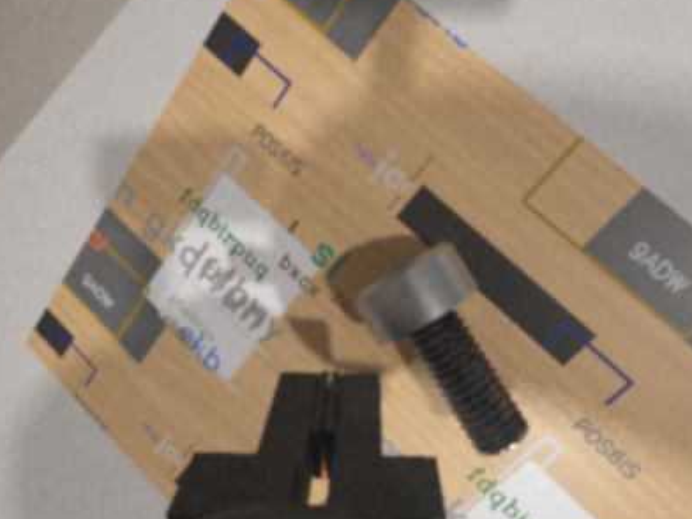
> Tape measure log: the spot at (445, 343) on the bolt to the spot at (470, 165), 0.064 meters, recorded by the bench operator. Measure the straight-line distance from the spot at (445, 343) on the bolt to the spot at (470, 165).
0.064 meters
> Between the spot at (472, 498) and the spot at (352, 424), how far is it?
About 0.09 meters
